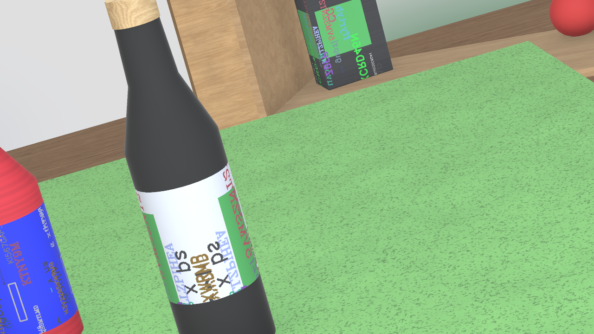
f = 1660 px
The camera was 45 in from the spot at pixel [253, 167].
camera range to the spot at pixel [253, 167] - 45 in
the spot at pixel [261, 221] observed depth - 40.2 in
